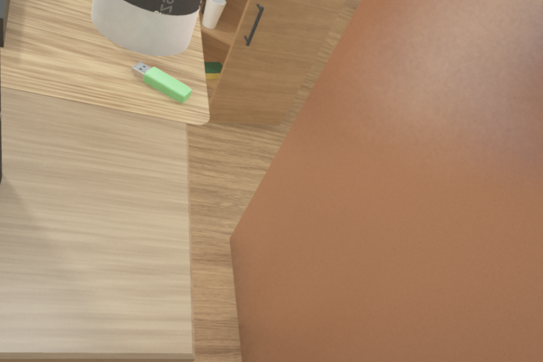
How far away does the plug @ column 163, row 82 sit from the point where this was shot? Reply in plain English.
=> The camera is 355 mm from the plug @ column 163, row 82.
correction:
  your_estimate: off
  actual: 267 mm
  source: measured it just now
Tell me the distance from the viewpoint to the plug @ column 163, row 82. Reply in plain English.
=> The depth is 267 mm.
